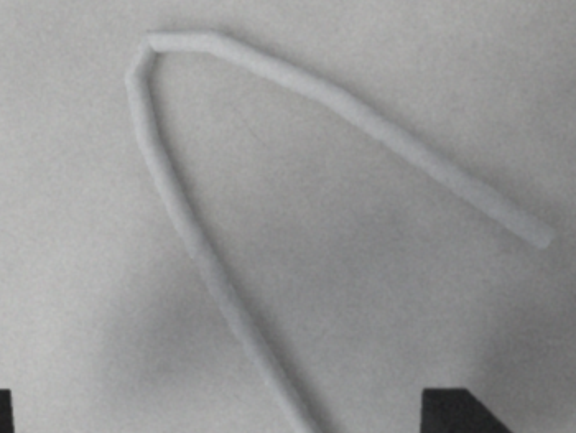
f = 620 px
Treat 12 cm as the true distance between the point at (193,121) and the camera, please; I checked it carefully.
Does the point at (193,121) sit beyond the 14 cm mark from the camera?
No
